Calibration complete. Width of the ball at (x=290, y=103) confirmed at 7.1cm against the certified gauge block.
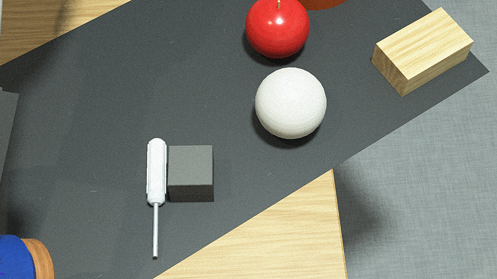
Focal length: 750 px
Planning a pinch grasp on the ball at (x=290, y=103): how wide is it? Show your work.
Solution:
Real size ≈ 7.1 cm (given)
Answer: 7.1 cm
